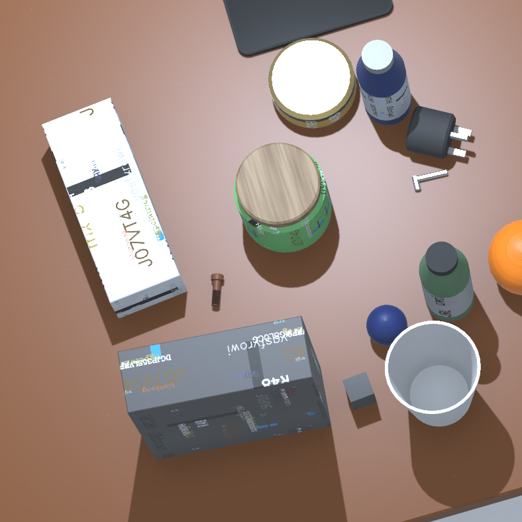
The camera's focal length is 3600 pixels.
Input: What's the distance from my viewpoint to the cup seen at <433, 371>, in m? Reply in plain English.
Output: The camera is 3.48 meters from the cup seen at <433, 371>.
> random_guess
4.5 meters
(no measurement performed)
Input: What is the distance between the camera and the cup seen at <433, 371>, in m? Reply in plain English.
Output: 3.48 meters from the camera.
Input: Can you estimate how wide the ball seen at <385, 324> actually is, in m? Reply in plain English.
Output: Approximately 0.04 meters.
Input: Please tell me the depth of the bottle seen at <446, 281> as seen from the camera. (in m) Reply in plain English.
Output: Its depth is about 3.38 meters.
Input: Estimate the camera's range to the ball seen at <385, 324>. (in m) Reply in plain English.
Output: Close to 3.46 meters.
